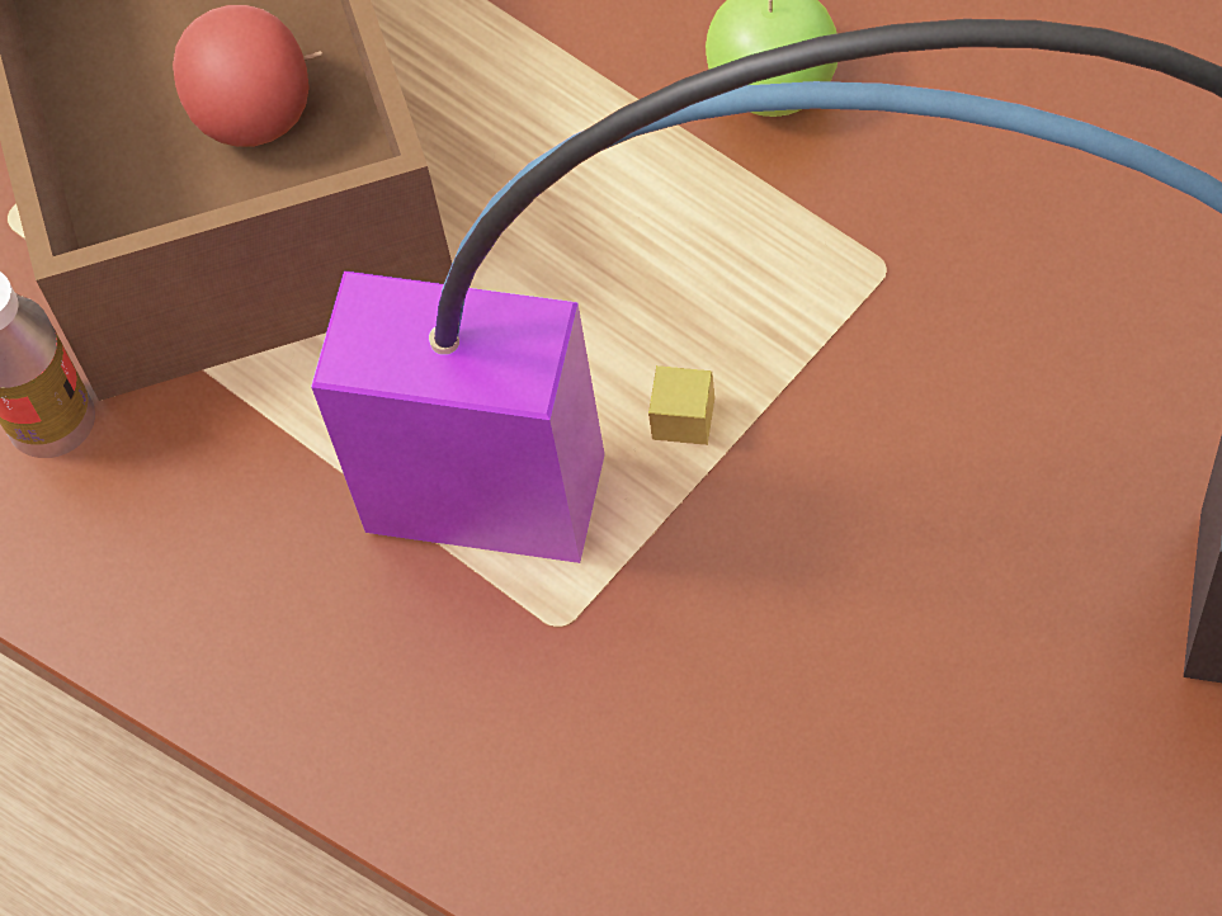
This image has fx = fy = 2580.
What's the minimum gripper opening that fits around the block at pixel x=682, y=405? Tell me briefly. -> Around 0.03 meters across.
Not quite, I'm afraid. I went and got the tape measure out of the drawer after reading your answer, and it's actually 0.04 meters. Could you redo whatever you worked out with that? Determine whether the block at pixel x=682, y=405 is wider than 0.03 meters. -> yep
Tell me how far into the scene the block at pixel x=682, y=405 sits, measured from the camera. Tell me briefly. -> 1.62 meters.
